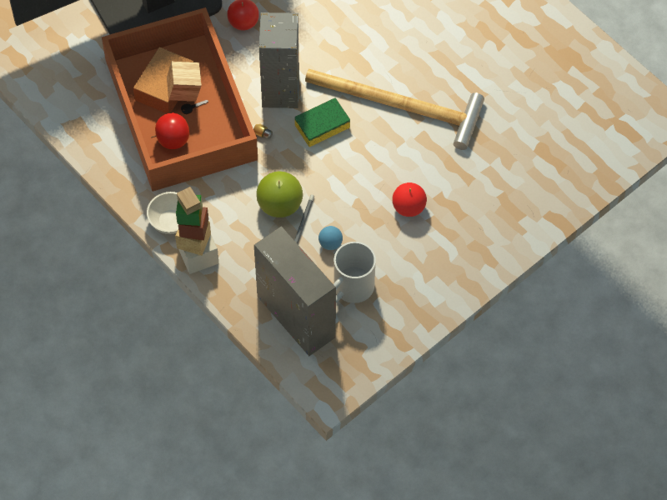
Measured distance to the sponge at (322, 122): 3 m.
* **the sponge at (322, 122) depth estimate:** 3 m
